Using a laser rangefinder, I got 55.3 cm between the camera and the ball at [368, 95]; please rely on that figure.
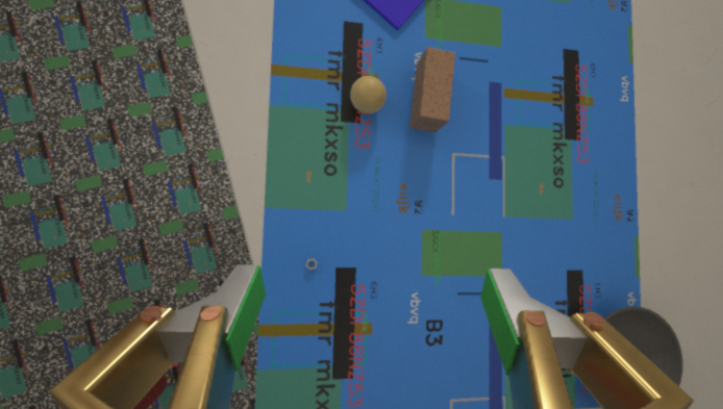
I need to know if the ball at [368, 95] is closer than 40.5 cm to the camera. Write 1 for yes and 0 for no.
0

